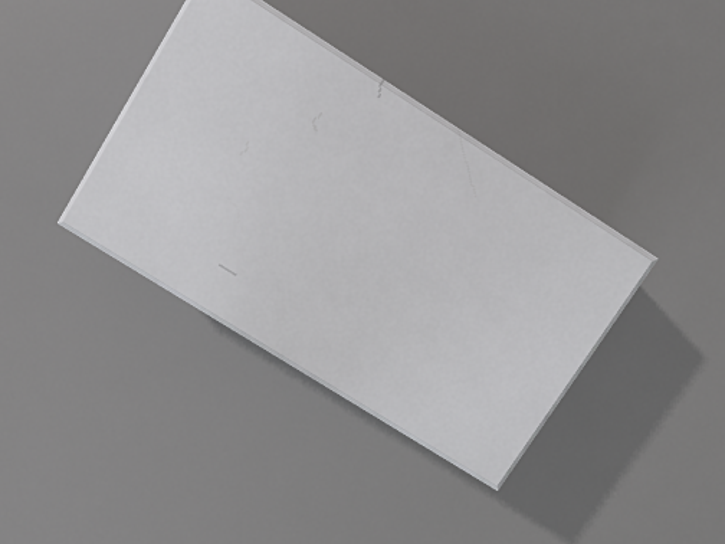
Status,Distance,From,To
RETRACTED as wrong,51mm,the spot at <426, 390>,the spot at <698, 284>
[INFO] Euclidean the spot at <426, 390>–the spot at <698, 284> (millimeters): 69
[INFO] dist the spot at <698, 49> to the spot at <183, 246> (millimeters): 107
